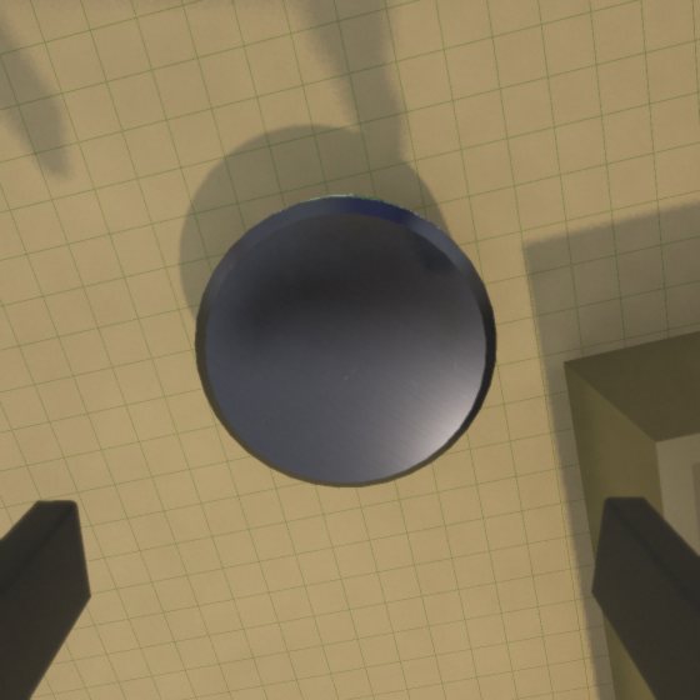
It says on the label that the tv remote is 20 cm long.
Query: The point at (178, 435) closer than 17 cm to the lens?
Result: no
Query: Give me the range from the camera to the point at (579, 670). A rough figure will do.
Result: Depth: 23 cm.
